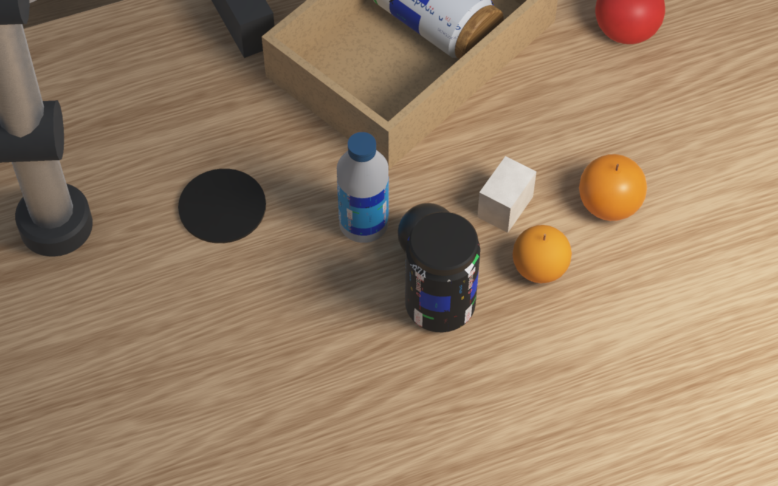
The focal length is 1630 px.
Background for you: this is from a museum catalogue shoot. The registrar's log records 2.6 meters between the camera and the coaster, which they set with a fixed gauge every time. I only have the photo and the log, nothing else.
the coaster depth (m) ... 2.6
